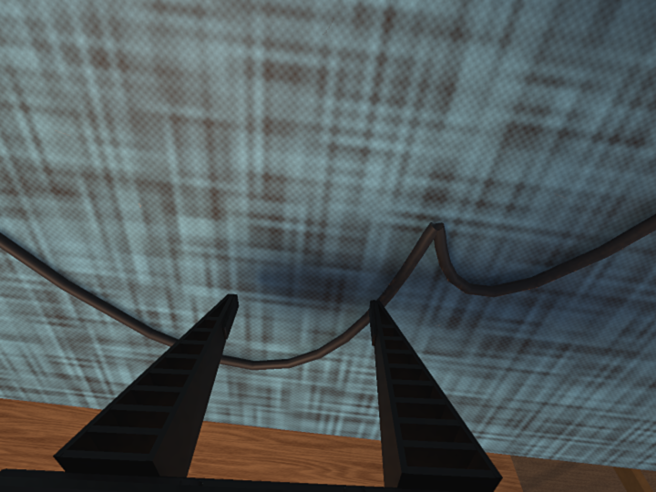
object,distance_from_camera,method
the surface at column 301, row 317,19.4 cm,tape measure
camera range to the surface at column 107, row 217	16.3 cm
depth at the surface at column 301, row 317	19.4 cm
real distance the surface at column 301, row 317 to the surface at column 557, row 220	13.2 cm
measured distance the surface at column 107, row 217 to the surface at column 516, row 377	24.3 cm
